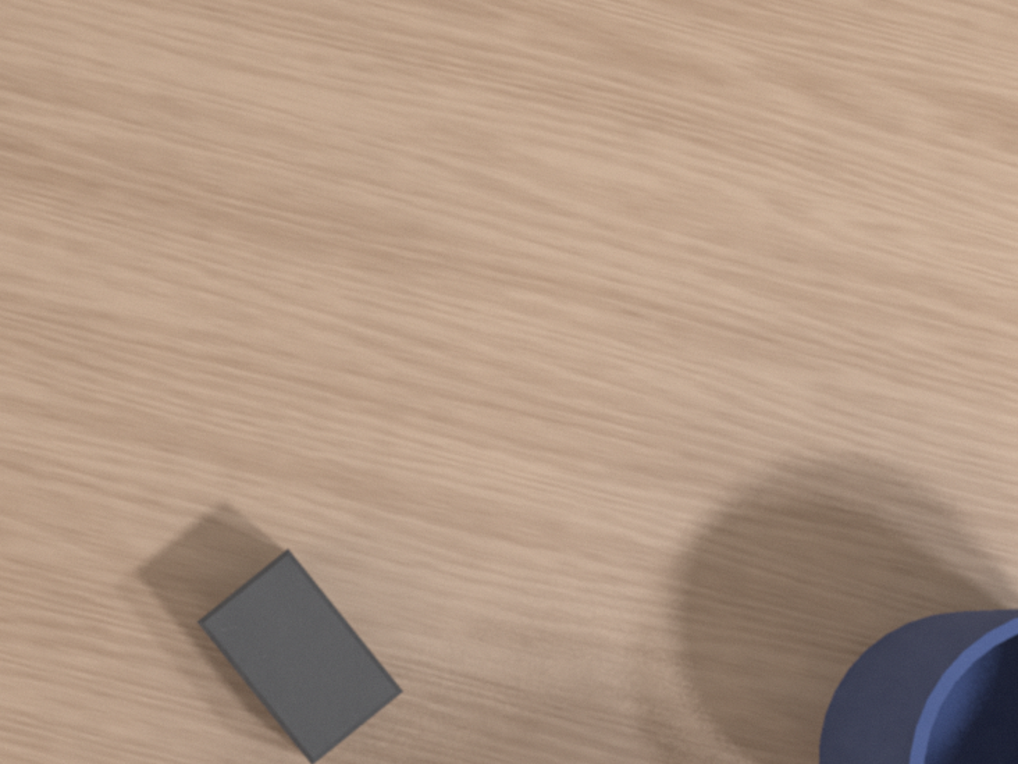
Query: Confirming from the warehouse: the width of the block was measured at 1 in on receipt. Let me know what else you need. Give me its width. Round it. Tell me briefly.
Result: 1 in, going by the figure you gave.
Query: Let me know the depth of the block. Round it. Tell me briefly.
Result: Depth: 21 in.
